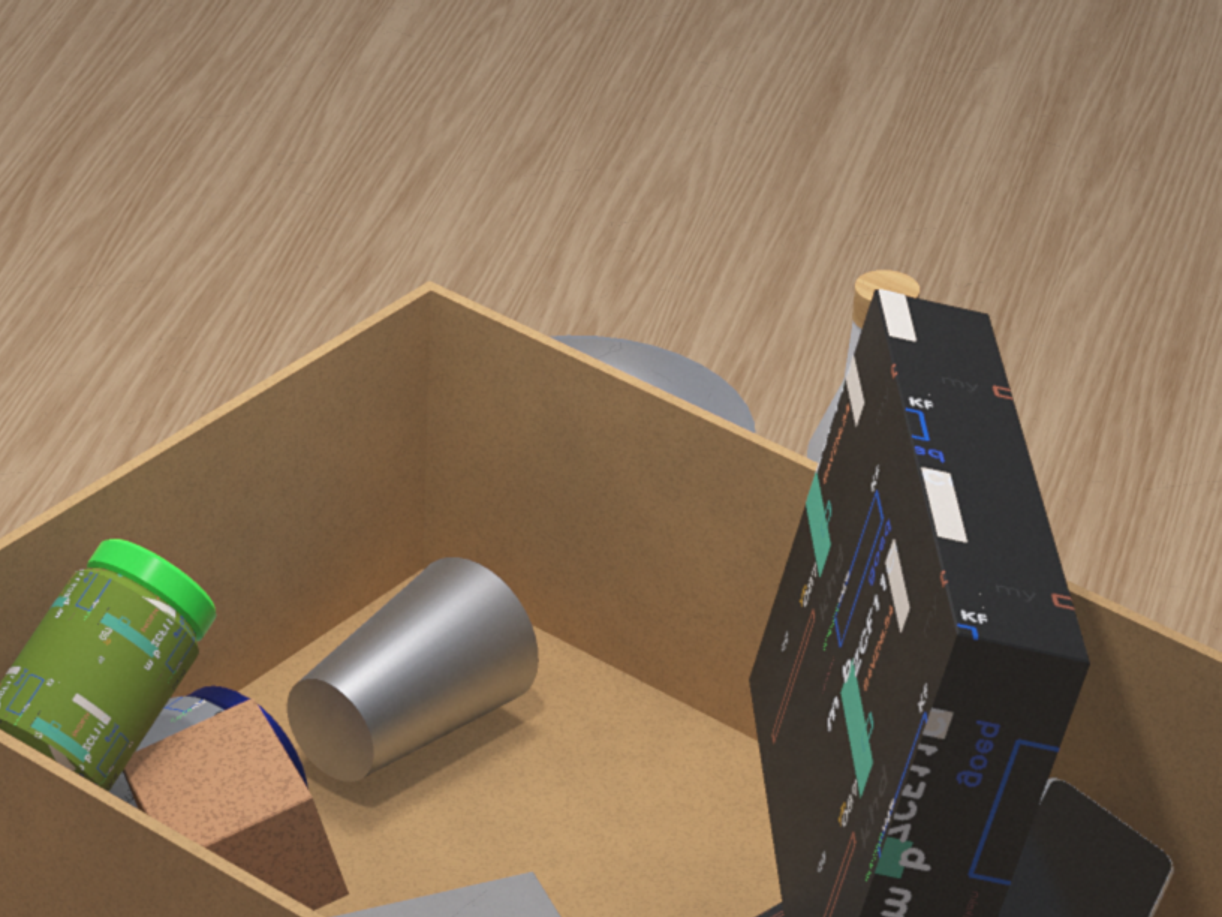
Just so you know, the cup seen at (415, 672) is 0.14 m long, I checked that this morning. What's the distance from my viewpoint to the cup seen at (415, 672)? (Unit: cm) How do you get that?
Physical size ≈ 14.0 cm (your figure)
Endpoints: (290, 726), (521, 606)
Size in the image = √((521 - 290)² + (726 - 606)²) = 260 px
Focal length ≈ 4300 px
Distance from the camera = focal length · physical size / size in the image = 4300 · 14.0 / 260 = 231.5 cm
